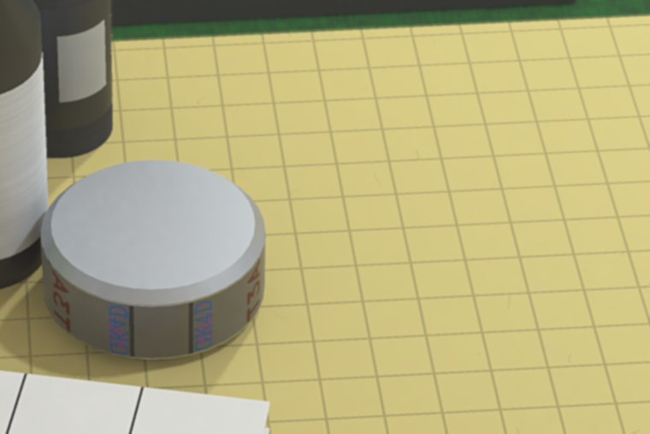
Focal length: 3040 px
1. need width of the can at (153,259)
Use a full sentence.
The width across the can at (153,259) works out to 0.083 metres.
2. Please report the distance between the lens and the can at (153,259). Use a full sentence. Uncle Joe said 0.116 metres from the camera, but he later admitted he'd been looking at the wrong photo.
Measured from the camera, the can at (153,259) is 1.131 metres away.
